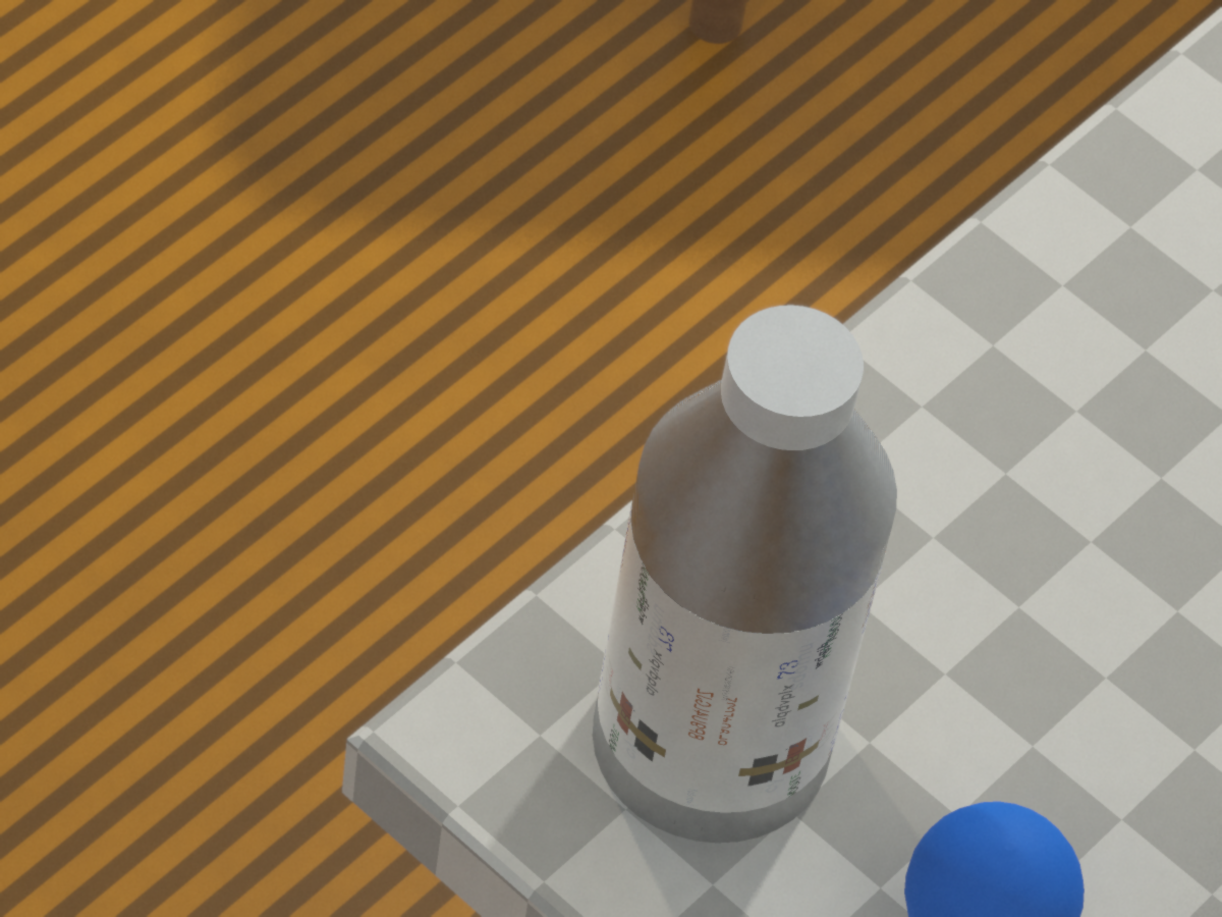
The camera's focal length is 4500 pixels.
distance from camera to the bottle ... 100.7 centimetres
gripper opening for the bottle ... 5.9 centimetres
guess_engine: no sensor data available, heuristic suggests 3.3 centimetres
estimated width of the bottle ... 5.9 centimetres
